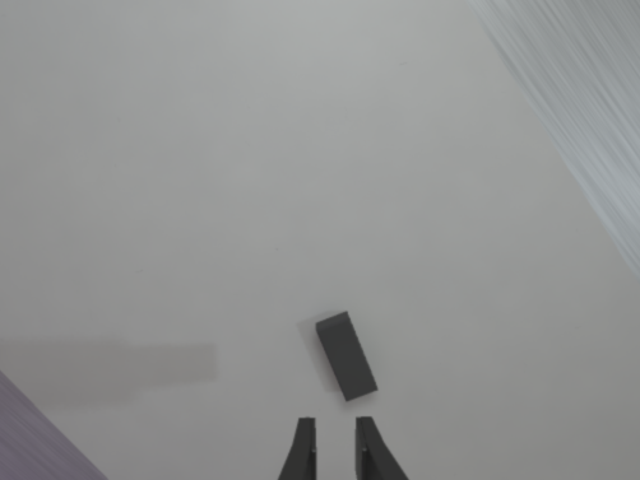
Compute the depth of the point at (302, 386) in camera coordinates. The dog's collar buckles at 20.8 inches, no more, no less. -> 9.7 inches.
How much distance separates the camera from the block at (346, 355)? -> 9.1 inches.
